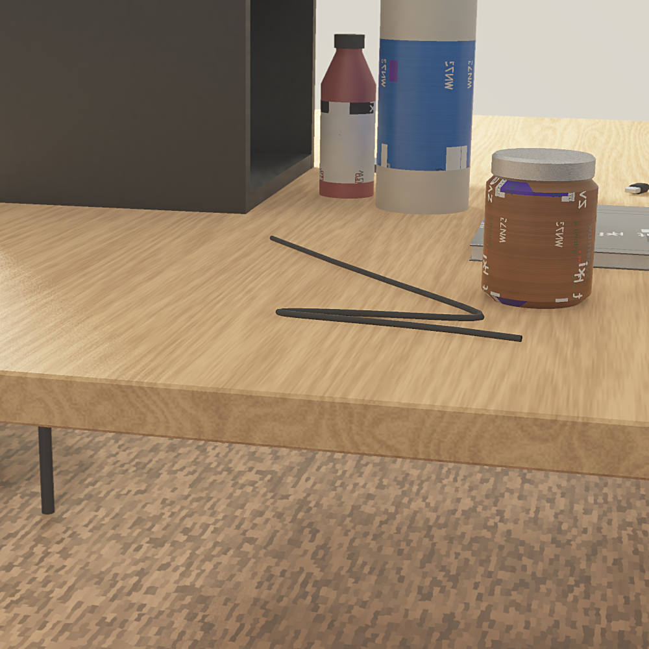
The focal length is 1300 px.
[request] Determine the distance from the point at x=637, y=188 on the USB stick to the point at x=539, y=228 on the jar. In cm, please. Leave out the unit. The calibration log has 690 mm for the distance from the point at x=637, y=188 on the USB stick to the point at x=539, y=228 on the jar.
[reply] 69
